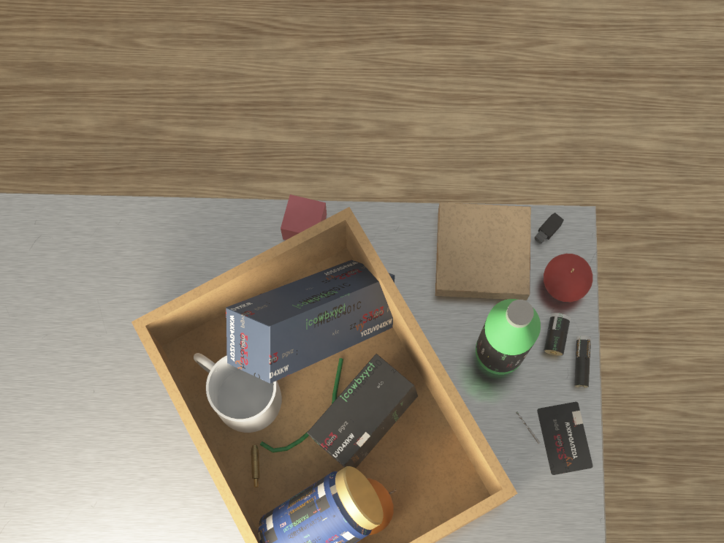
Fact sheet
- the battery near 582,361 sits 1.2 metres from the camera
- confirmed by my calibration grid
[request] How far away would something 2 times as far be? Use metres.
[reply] 2.4 metres
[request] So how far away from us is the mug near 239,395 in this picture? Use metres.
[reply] 1.2 metres
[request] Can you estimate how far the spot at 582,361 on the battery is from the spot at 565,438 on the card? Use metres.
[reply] 0.08 metres
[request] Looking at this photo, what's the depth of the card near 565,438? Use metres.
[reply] 1.19 metres
